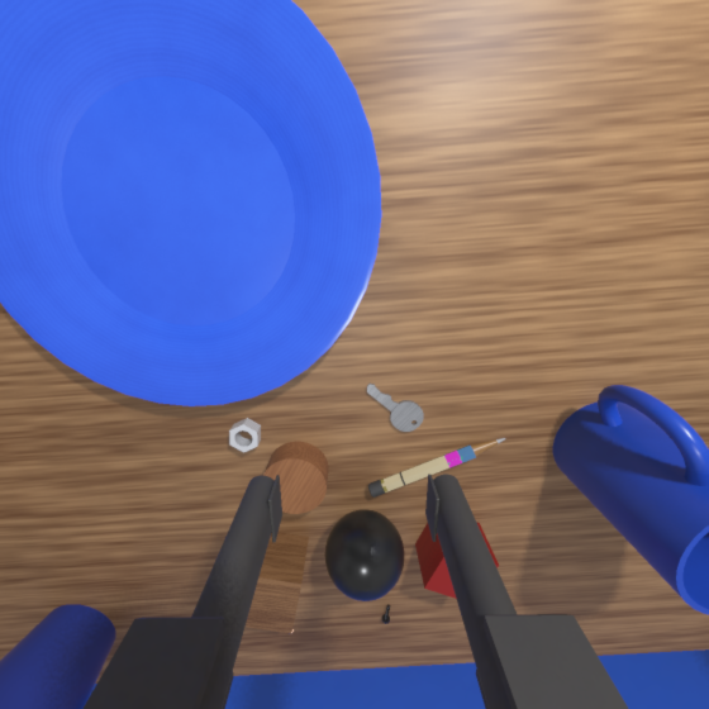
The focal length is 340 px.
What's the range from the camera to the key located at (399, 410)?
9.5 in.

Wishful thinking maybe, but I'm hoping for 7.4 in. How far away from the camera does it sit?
9.5 in.

